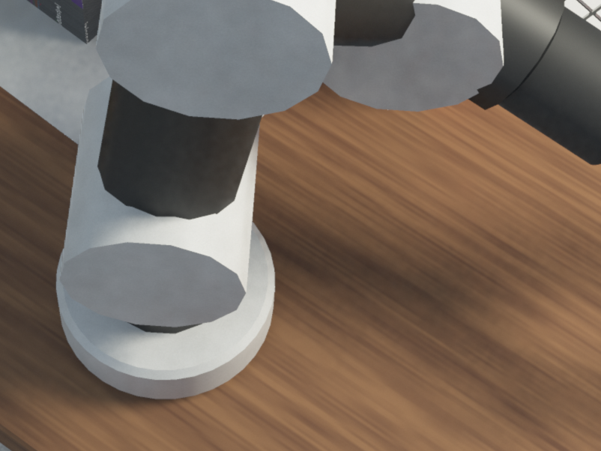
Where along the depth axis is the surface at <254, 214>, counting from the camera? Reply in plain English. It's roughly 40.7 inches from the lens.
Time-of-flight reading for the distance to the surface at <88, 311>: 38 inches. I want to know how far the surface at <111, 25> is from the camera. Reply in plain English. 26.6 inches.
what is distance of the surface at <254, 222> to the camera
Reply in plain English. 40.9 inches from the camera.
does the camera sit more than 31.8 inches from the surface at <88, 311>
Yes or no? Yes.
